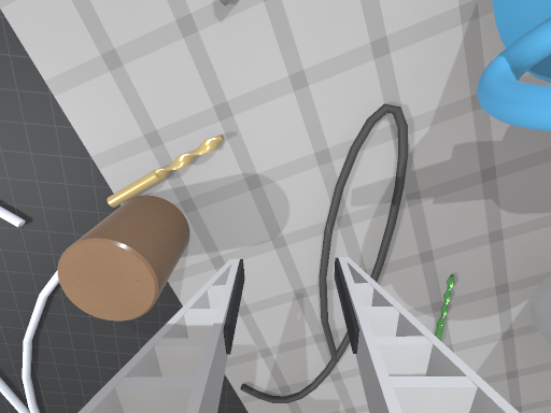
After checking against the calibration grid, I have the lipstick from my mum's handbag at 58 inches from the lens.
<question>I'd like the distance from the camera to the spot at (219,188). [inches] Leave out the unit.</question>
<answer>5.6</answer>
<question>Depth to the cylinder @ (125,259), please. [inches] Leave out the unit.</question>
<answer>4.2</answer>
